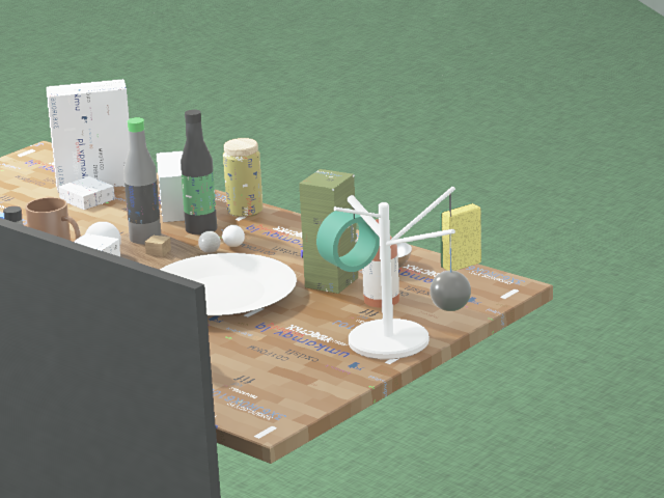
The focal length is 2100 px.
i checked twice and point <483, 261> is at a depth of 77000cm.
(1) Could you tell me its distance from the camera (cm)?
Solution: 77000cm can't be right. It looks like about 585cm.
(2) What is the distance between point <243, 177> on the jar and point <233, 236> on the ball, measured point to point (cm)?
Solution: About 16cm
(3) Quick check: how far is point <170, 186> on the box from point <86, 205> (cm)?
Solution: About 20cm
